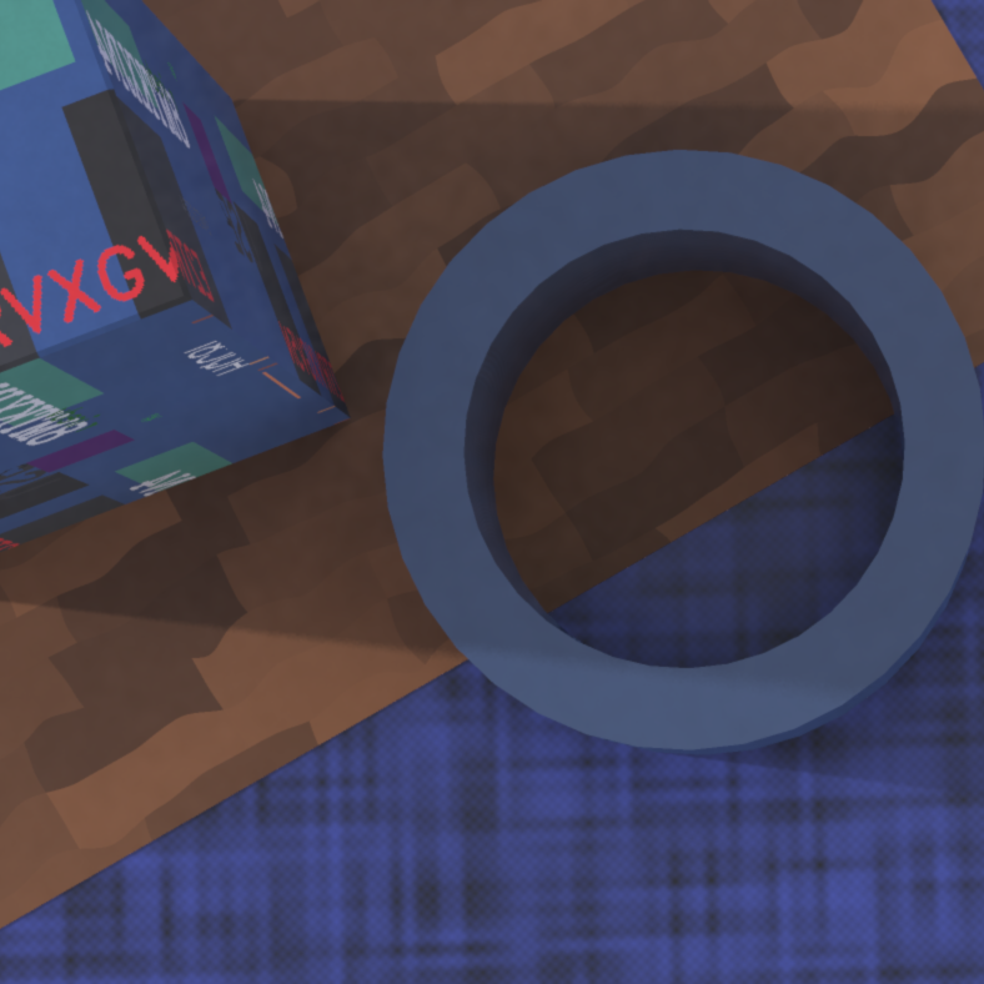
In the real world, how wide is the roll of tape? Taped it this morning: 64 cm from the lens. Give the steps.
Distance ≈ 64.0 cm (as stated)
Edge pixels: (394, 377), (974, 522)
Size in pixels = √((974 − 394)² + (522 − 377)²) = 598 px
Focal length ≈ 3740 px
True size = distance × size in pixels ÷ focal length = 64.0 × 598 ÷ 3740 = 10.2 cm
